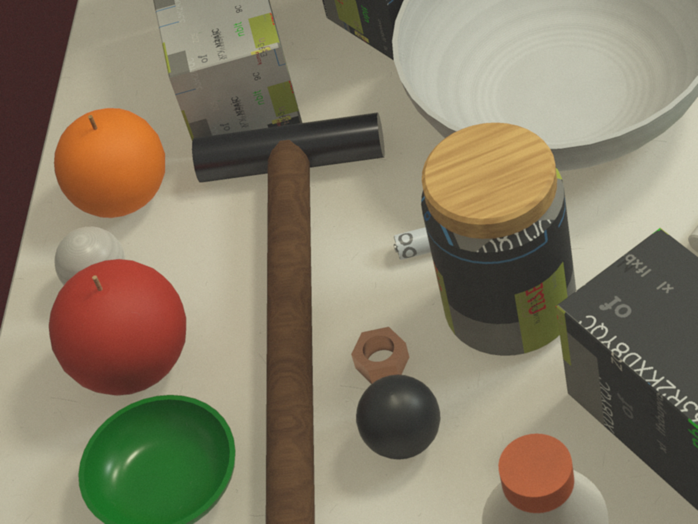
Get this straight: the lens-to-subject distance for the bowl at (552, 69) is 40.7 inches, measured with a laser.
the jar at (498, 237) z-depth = 33 inches
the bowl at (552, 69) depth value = 40.7 inches
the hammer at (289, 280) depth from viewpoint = 37.1 inches
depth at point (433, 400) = 34.3 inches
